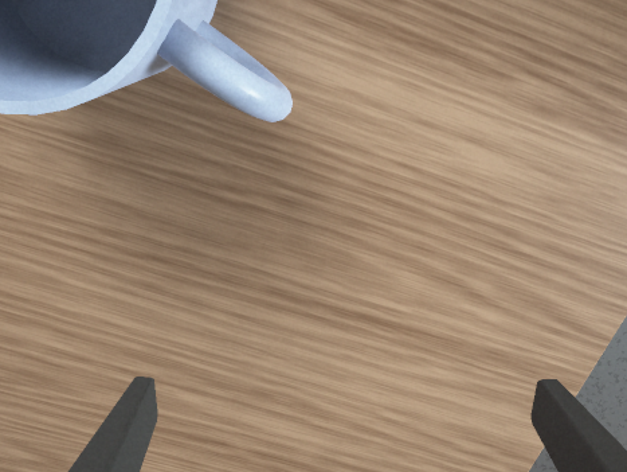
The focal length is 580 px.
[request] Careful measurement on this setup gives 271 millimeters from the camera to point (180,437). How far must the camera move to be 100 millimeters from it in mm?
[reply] It works out to 171 millimeters.
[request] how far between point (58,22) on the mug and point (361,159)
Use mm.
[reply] 119 millimeters
